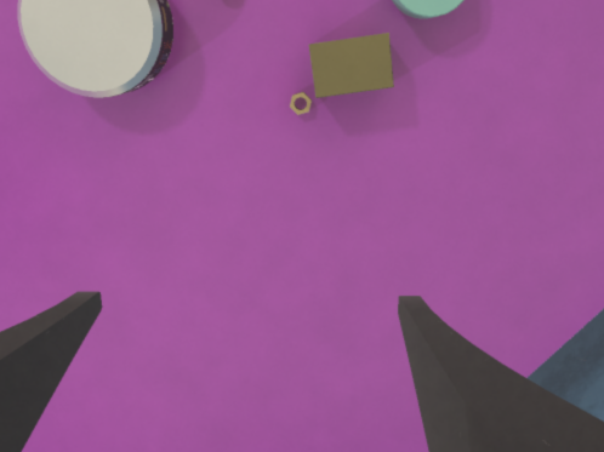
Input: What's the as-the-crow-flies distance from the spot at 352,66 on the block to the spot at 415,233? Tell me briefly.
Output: About 129 millimeters.
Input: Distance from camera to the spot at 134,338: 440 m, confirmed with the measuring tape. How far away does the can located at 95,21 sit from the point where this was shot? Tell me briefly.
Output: Close to 334 millimeters.
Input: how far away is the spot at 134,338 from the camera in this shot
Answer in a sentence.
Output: It looks closer to 436 millimeters, so I'd double-check that 440 m.
